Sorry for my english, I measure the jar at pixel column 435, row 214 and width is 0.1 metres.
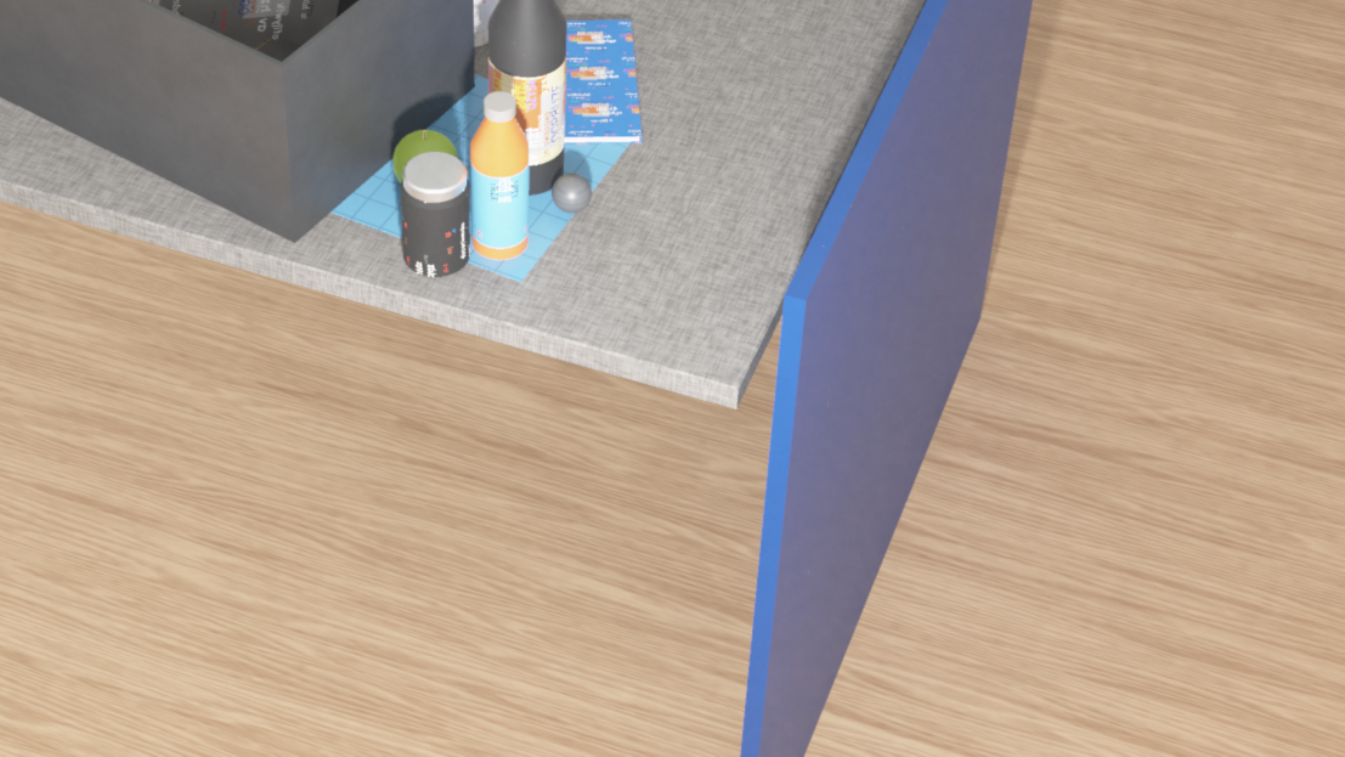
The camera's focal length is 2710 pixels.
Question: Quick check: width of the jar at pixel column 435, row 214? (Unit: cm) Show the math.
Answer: Actual span ≈ 10.0 cm, as given
Answer: 10.0 cm
